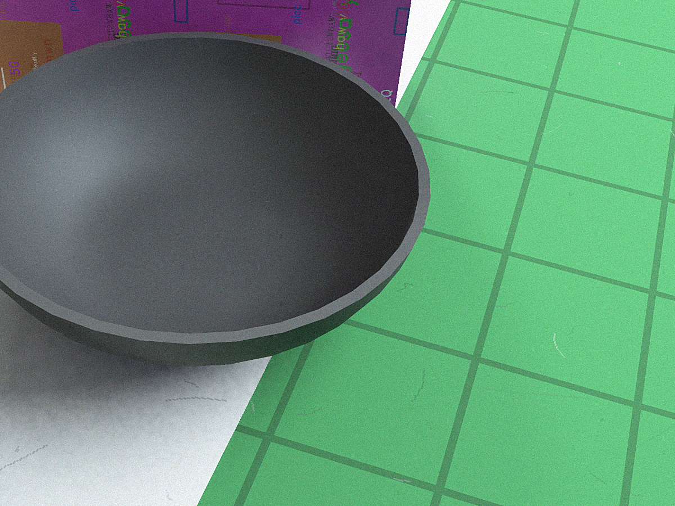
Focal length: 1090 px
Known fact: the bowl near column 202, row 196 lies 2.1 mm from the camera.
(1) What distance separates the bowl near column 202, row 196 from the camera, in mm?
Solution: That 2.1 mm doesn't fit this picture. I'd estimate 319 mm.
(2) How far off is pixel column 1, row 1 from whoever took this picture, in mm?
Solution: 320 mm.
